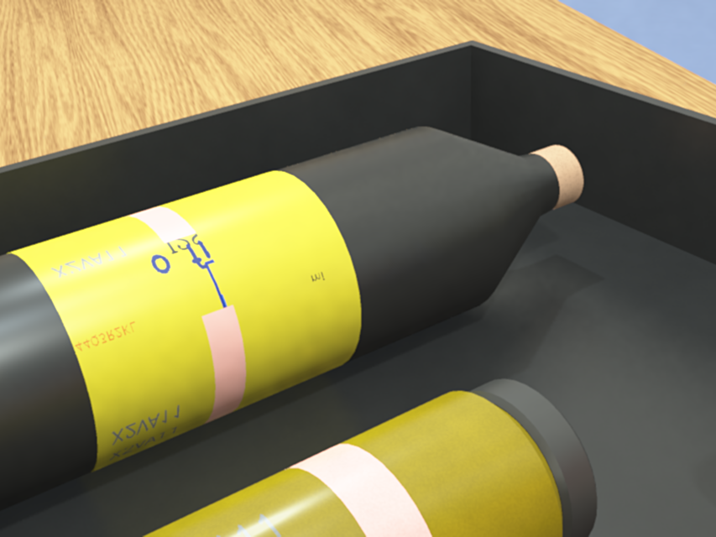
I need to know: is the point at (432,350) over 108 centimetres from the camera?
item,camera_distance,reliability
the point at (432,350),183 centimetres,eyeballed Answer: nope
